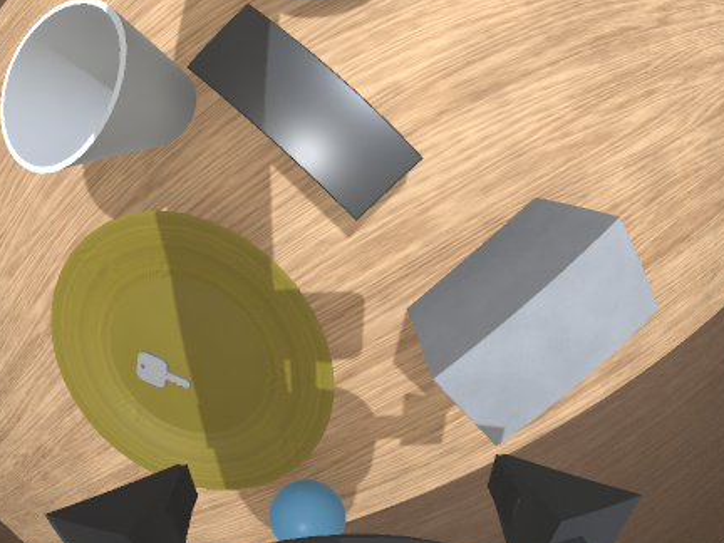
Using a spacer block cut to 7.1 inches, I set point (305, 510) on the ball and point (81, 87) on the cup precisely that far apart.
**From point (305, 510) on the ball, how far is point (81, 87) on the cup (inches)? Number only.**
7.1

